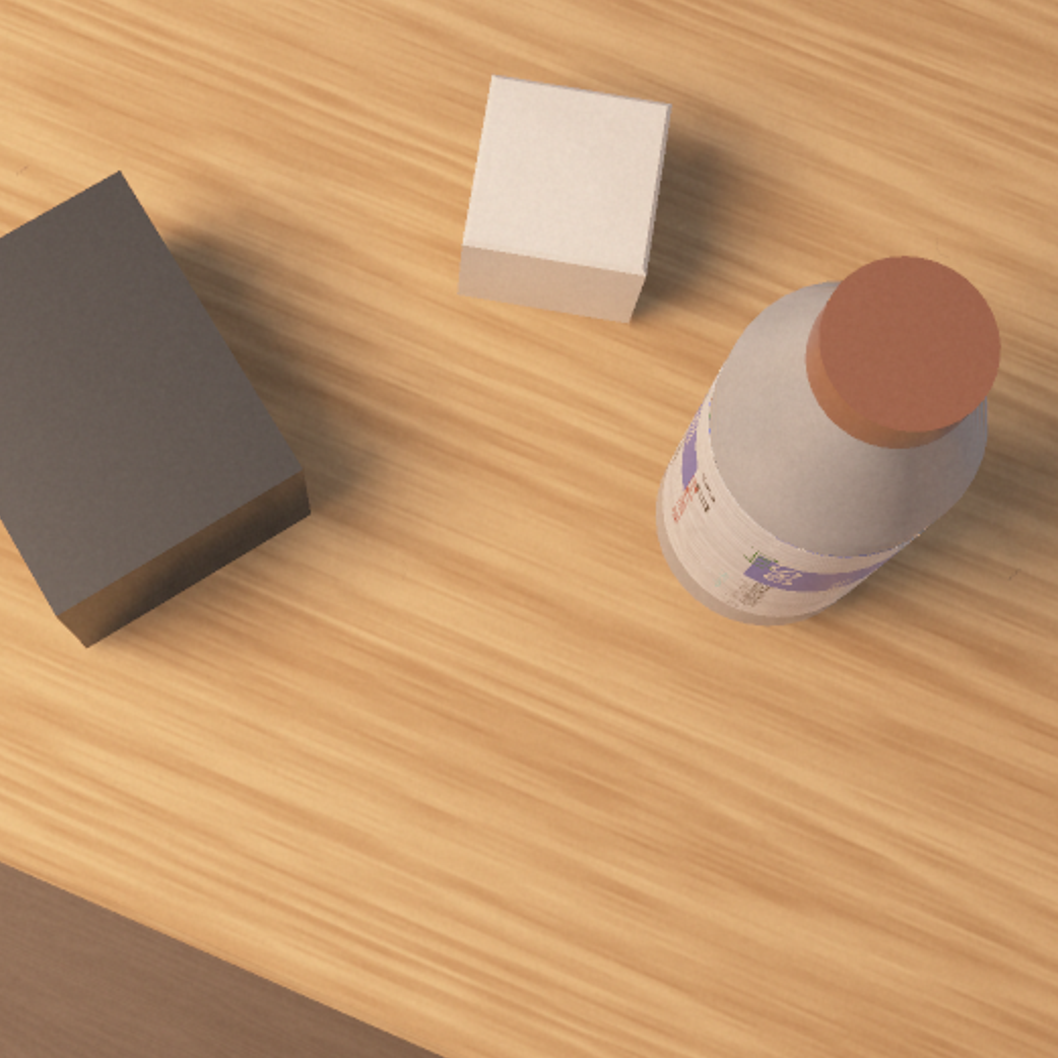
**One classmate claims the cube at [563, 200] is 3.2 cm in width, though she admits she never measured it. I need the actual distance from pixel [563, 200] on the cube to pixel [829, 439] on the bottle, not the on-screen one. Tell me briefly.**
That's roughly 12.4 cm.

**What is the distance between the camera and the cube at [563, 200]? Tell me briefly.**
That's 50.1 cm.

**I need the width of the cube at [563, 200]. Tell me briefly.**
Maybe 4 cm.

